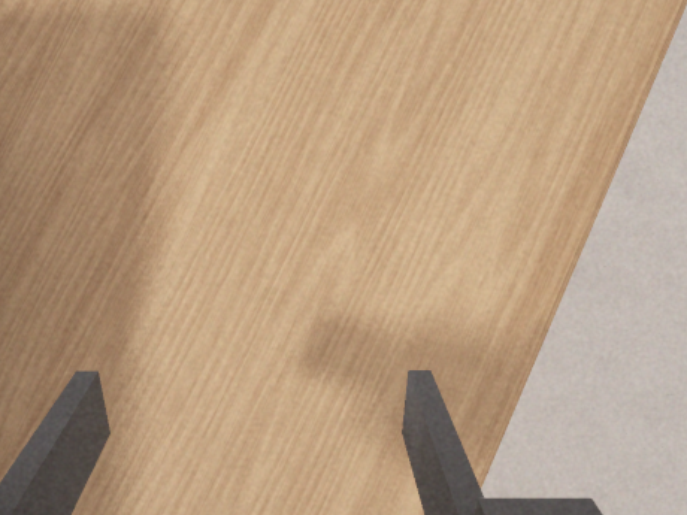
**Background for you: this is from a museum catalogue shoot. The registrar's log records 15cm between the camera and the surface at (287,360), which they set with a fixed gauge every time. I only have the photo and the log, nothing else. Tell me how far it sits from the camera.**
15cm

